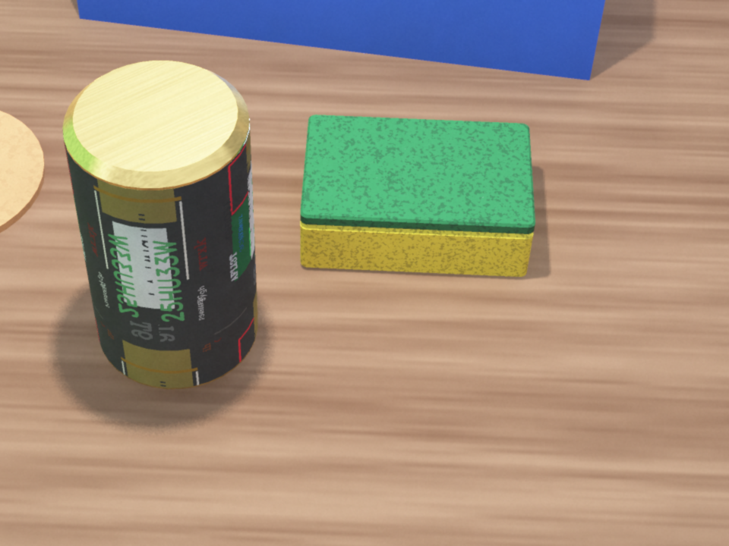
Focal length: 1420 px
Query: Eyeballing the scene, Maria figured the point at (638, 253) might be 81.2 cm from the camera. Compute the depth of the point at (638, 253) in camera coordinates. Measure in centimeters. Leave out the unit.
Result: 62.8
